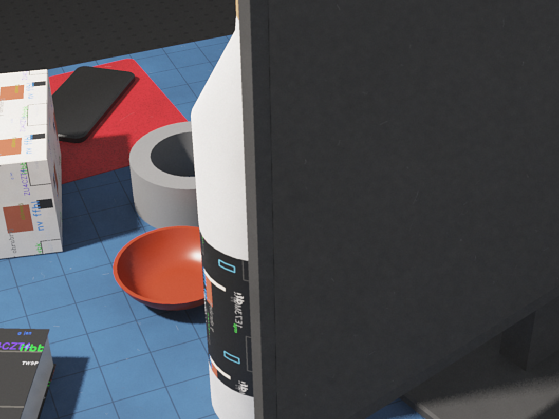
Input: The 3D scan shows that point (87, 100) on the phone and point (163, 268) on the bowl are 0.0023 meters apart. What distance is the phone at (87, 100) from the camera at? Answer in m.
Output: about 1.083 meters
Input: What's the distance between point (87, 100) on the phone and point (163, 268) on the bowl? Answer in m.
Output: 0.0023 meters can't be right. It looks like about 0.296 meters.
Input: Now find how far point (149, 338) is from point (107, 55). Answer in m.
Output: about 2.333 meters
